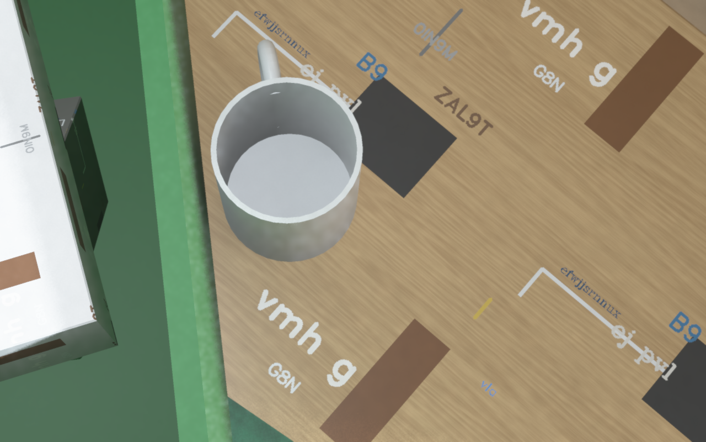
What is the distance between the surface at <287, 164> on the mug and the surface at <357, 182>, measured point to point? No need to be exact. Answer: Roughly 10 cm.
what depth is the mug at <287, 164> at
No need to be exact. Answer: 85 cm, roughly.
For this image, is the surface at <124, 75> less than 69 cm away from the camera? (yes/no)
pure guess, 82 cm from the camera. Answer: No.
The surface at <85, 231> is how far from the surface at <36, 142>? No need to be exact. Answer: It's about 5 cm.
